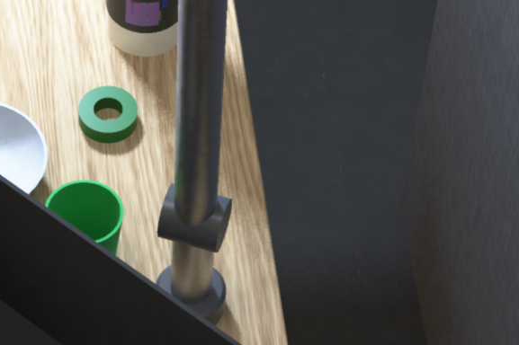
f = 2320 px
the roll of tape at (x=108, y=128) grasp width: 0.06 metres
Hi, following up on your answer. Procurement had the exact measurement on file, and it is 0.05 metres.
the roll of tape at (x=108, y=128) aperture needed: 0.05 metres
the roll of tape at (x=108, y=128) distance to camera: 1.97 metres
